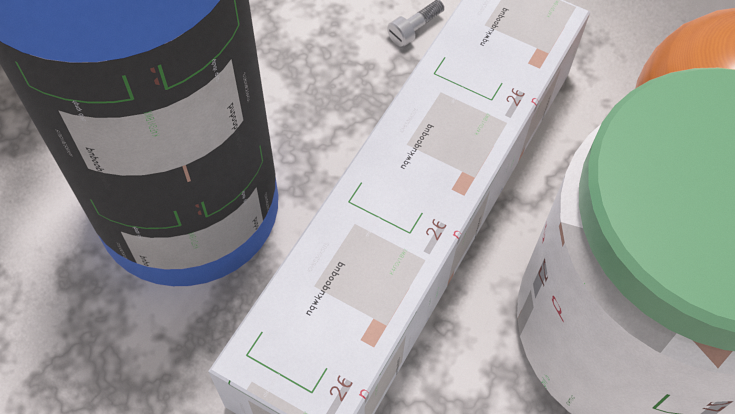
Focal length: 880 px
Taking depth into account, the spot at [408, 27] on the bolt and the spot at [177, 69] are 16 centimeters apart.
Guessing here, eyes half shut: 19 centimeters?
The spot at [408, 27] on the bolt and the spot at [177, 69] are 16 centimeters apart.
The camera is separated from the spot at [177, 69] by 21 centimeters.
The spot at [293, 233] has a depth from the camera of 32 centimeters.
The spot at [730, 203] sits 22 centimeters from the camera.
